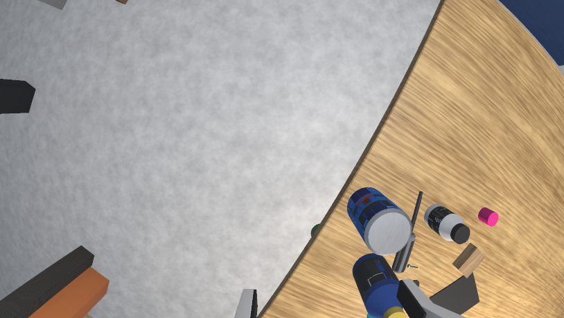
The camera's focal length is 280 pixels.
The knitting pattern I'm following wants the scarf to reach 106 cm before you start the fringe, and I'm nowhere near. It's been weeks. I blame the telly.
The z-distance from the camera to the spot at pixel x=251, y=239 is 121.4 cm.
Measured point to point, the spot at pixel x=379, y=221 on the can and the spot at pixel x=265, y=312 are 30.9 cm apart.
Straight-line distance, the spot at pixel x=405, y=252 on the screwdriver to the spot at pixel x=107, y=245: 142.6 cm.
